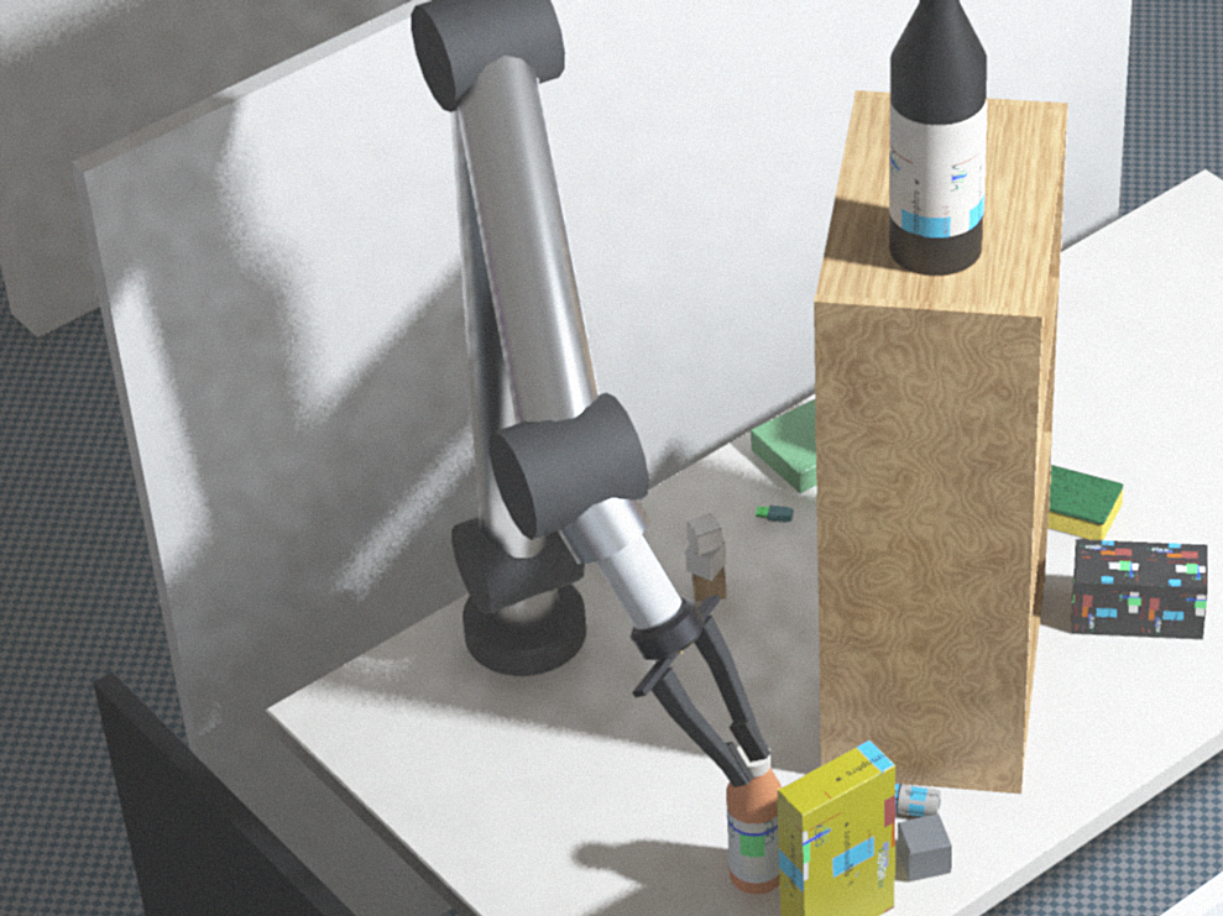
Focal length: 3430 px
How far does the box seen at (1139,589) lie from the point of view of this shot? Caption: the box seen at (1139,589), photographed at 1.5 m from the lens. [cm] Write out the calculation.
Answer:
Distance from the camera ≈ 150.0 cm (as stated)
So the depth is 150.0 cm.
